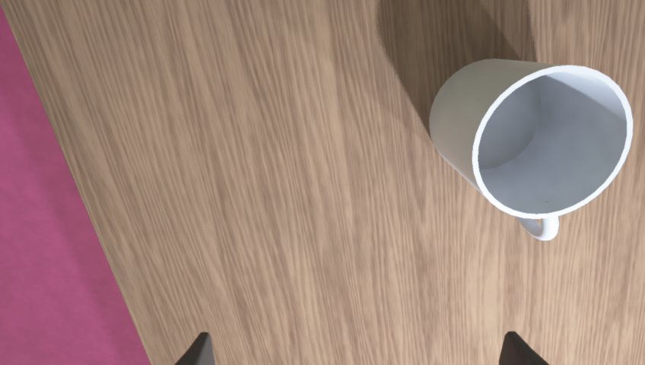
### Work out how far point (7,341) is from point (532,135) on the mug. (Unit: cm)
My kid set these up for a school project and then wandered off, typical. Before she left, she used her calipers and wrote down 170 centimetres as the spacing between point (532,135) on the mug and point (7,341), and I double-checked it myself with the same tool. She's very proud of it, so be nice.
170

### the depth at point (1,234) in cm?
115.1

